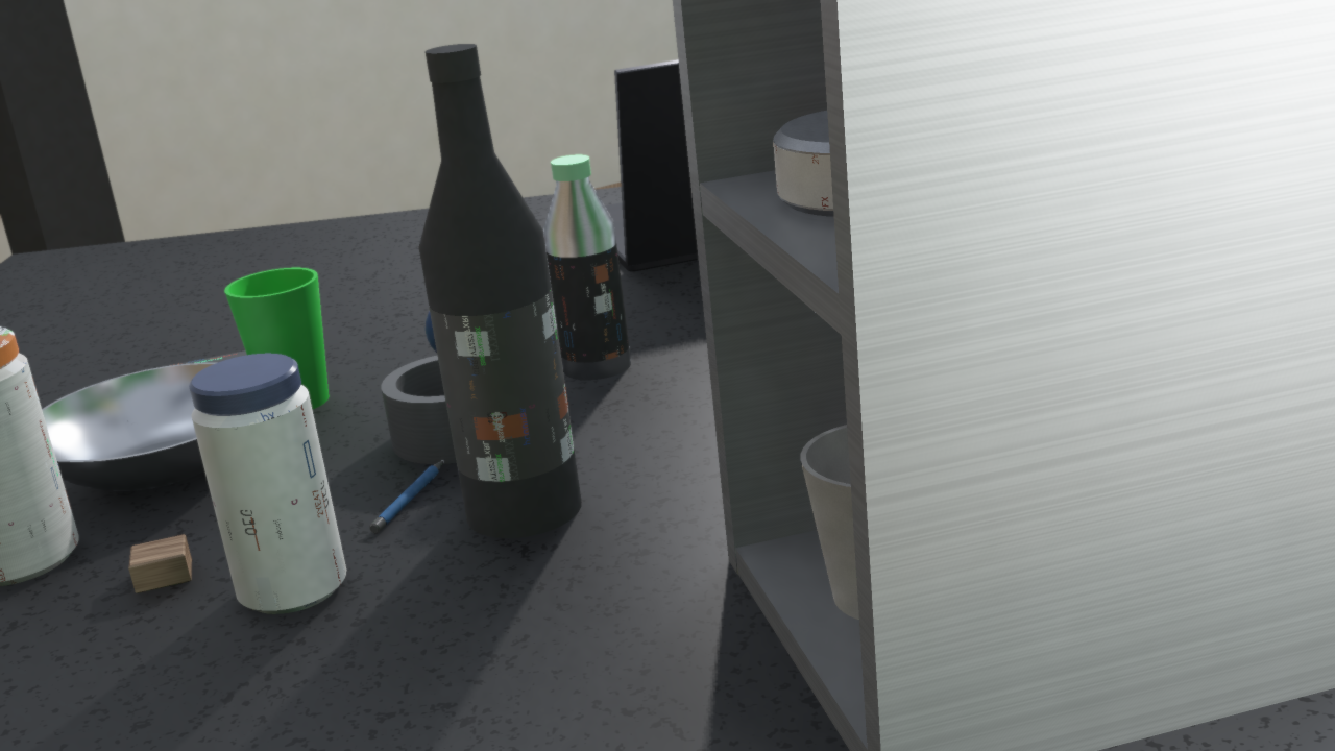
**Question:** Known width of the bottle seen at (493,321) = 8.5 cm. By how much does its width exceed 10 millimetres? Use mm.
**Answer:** Going by the figure you gave, it's 75 millimetres.

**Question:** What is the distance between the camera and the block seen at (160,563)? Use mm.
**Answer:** Depth: 1006 millimetres.

